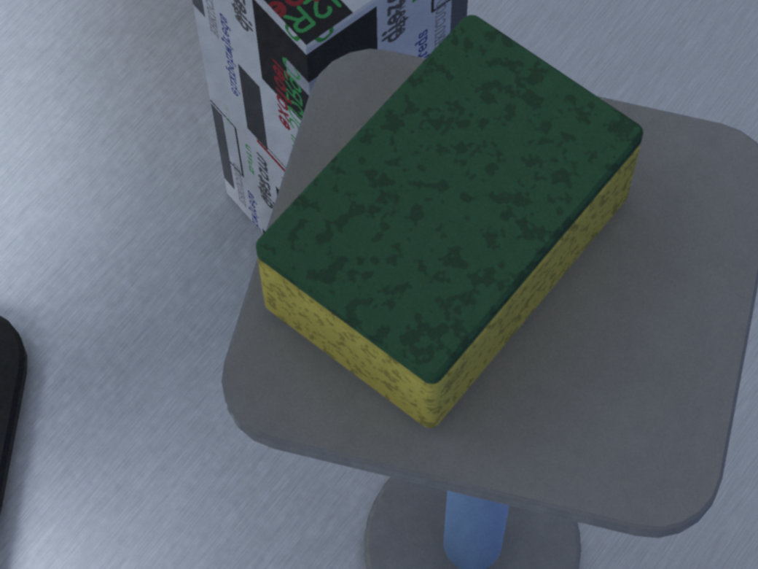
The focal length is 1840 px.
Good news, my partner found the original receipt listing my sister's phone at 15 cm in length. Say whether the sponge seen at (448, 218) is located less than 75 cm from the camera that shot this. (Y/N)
Y.
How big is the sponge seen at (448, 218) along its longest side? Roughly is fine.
The true length of the sponge seen at (448, 218), not its pixel size, is 10 cm.
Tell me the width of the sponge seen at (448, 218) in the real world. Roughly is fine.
Edge to edge, the sponge seen at (448, 218) spans 7 cm.
